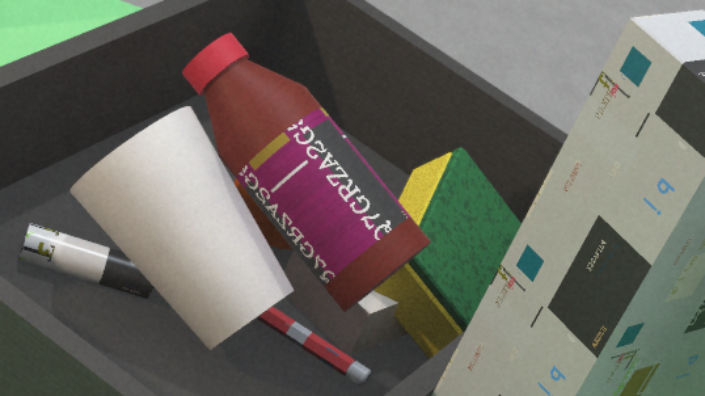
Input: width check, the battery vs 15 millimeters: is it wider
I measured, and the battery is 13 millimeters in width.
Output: no
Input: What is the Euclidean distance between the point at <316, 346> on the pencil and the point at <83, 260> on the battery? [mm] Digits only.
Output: 93
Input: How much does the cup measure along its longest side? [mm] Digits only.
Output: 76
